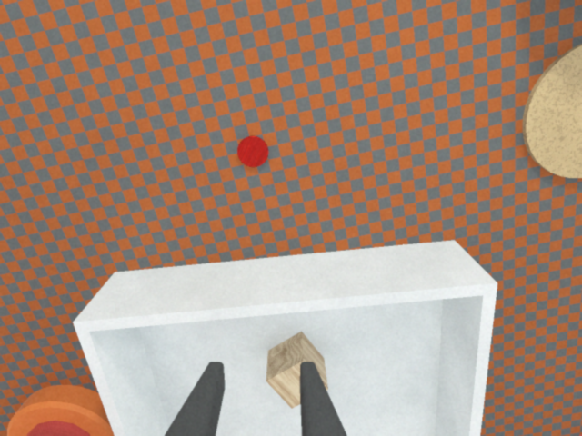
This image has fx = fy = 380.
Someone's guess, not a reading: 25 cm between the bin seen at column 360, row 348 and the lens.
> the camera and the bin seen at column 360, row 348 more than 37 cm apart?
no
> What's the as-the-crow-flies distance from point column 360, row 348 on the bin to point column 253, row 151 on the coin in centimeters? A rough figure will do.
18
